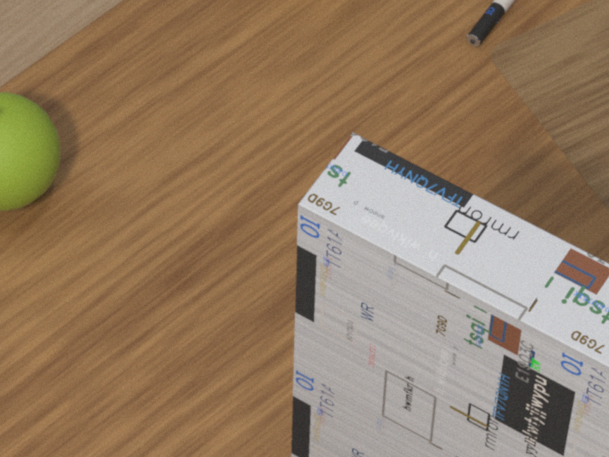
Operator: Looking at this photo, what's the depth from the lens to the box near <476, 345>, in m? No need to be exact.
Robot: 1.5
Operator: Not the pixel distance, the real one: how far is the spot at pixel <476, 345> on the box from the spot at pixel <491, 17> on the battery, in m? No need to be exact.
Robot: 0.4
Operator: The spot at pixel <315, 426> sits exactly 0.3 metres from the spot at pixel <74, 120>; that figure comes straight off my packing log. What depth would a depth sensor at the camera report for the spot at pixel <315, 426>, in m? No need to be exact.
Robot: 1.6
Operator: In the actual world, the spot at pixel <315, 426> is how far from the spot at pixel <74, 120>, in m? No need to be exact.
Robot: 0.3
